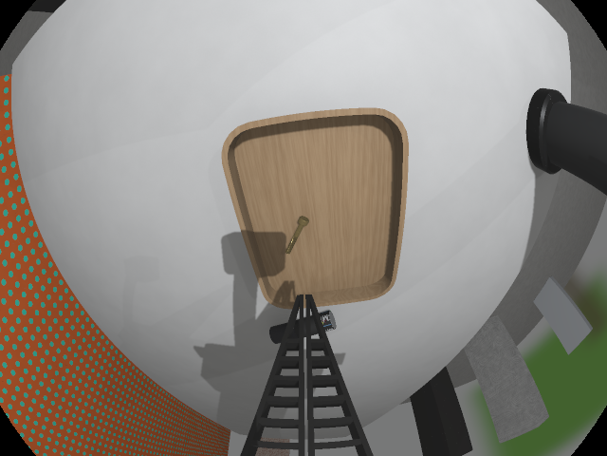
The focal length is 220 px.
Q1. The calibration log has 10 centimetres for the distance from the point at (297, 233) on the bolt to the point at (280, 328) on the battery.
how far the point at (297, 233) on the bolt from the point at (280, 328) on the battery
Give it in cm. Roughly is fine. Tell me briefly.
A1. That's given as 10 centimetres.

